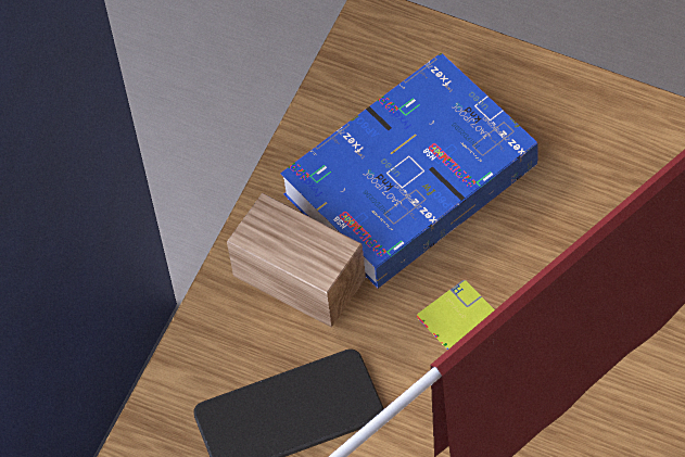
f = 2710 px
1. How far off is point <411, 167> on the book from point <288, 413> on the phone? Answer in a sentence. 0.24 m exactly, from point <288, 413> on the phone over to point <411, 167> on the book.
From point <288, 413> on the phone to point <411, 167> on the book it is 0.24 m.
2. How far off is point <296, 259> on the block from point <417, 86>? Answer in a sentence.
Measured in 3D, the distance from point <296, 259> on the block to point <417, 86> is 0.21 m.
